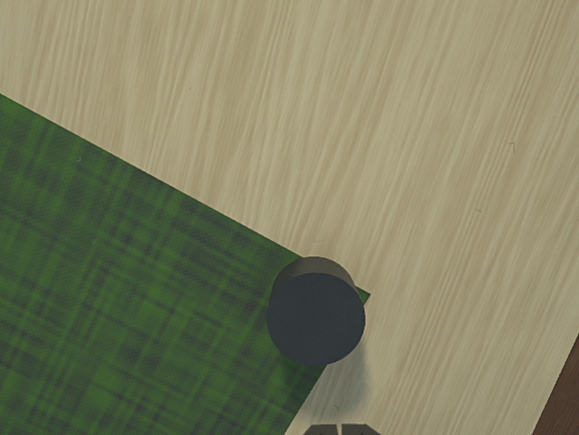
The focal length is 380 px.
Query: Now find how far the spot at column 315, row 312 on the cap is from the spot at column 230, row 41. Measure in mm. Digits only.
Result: 134
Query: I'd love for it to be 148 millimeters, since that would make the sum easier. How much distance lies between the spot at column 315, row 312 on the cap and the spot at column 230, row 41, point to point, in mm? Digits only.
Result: 134
